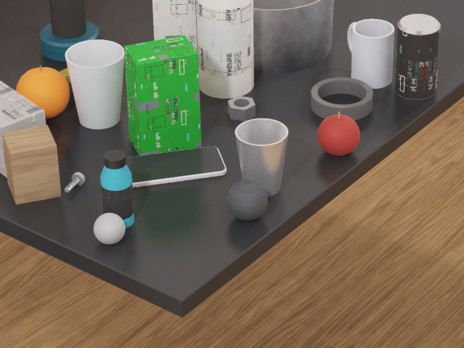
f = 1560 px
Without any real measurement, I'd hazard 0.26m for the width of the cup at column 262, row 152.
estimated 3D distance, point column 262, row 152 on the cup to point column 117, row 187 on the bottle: 0.21m
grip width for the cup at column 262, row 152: 0.06m
